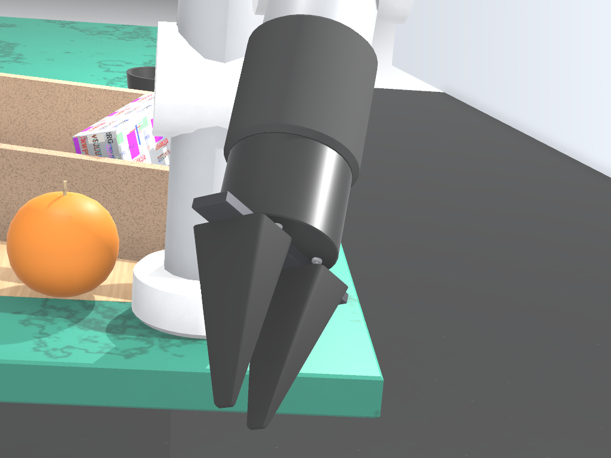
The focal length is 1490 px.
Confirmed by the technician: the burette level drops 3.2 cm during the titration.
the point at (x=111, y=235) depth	104.6 cm
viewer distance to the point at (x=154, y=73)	148.6 cm
